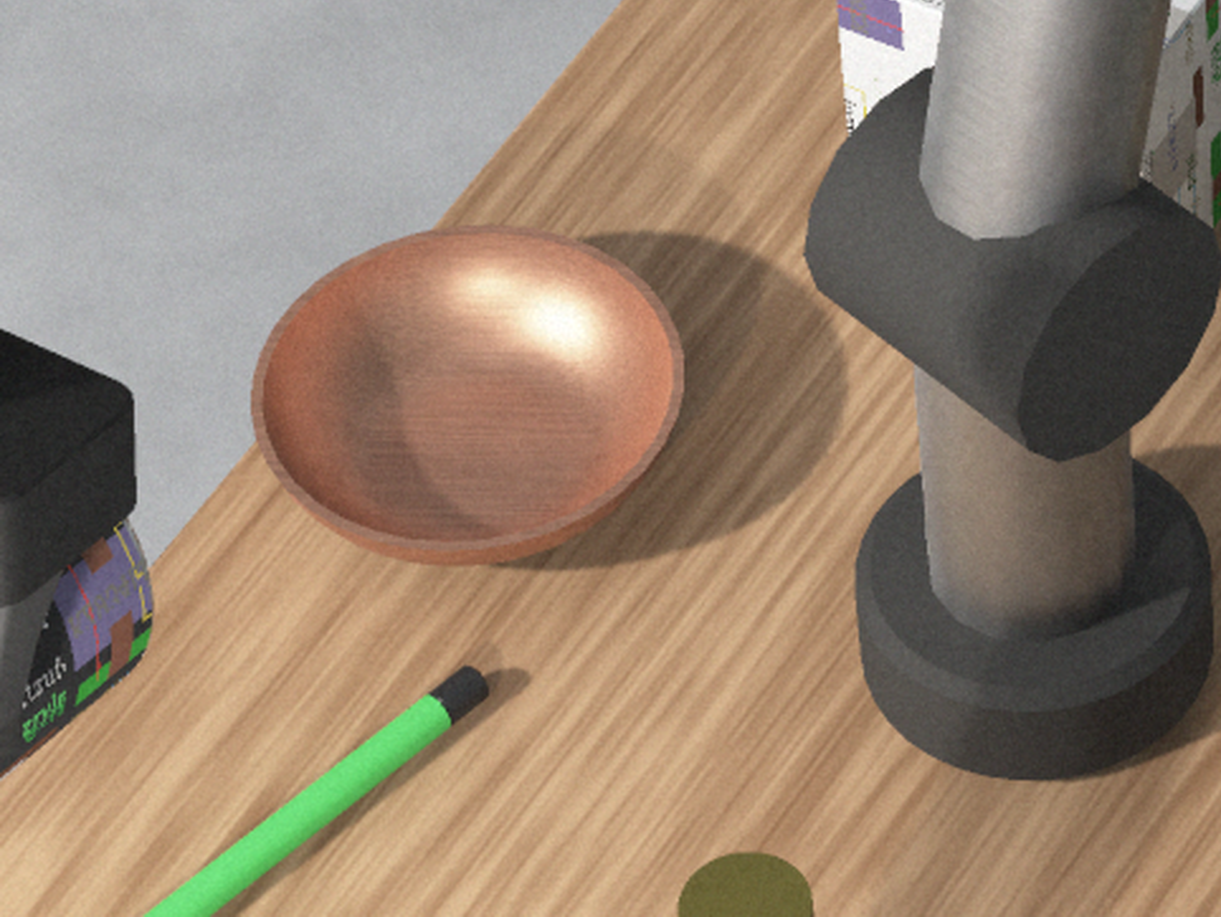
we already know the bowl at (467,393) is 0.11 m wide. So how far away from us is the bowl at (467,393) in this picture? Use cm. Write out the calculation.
Physical size = 11.0 cm (from the question)
Endpoints: (252, 396), (680, 396)
Size in pixels = 680 - 252 = 428 px
Focal length ≈ 7340 px
Depth = focal length · physical size / size in pixels = 7340 · 11.0 / 428 = 188.6 cm
